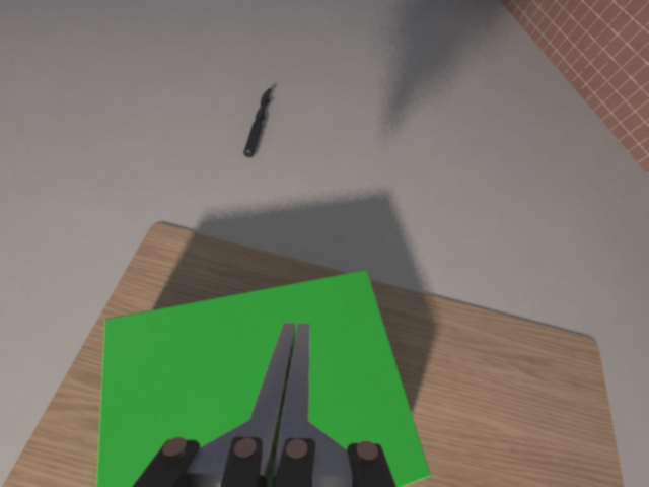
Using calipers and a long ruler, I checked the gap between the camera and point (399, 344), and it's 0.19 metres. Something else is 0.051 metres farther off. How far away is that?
0.241 metres
